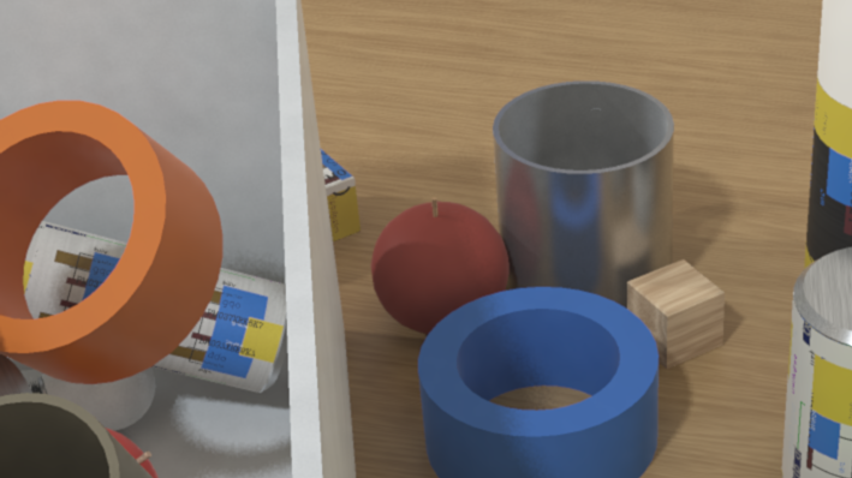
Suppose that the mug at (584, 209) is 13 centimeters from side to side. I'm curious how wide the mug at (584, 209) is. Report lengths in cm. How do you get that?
Actual span = 13.0 cm (your figure)
There's nothing to calculate: the width is 13.0 cm.
